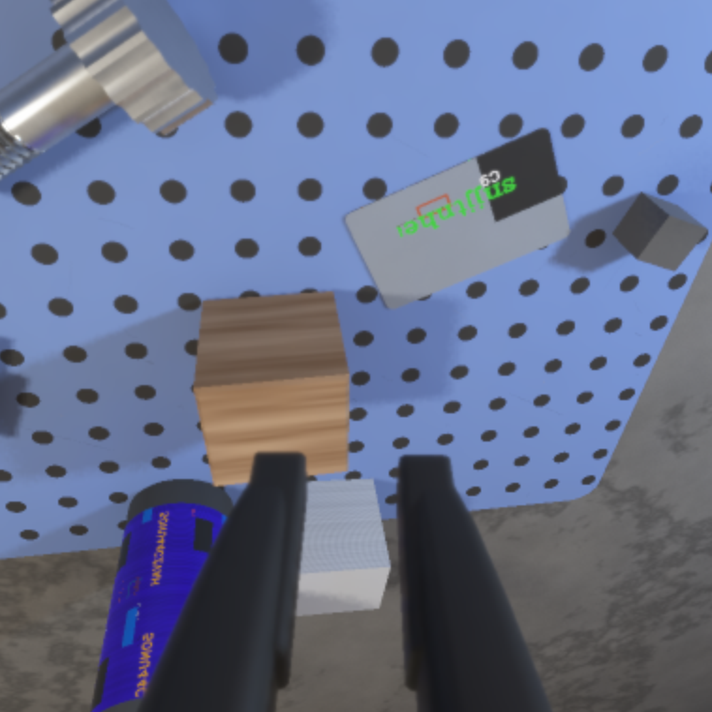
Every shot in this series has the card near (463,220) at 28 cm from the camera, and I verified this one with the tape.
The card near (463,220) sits 28 cm from the camera.
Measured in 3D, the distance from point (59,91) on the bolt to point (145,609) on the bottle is 25.1 cm.
